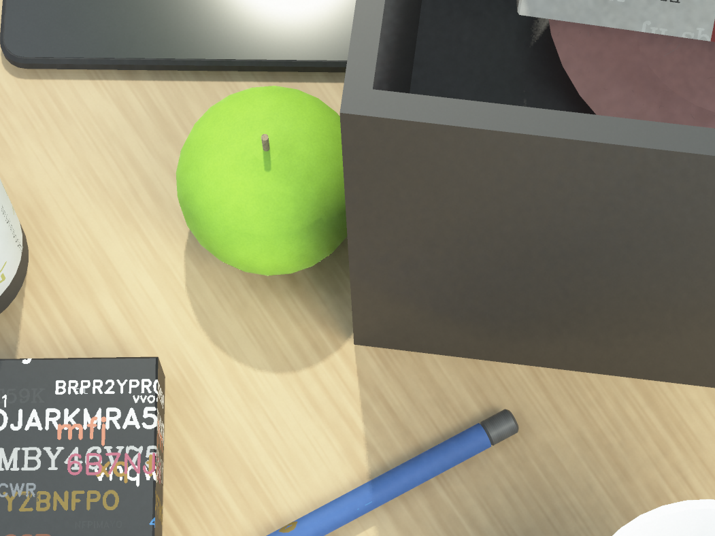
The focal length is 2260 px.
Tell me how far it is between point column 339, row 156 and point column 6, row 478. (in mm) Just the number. 163
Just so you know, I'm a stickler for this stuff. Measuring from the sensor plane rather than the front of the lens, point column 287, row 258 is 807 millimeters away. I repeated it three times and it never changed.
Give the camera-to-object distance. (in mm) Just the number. 807
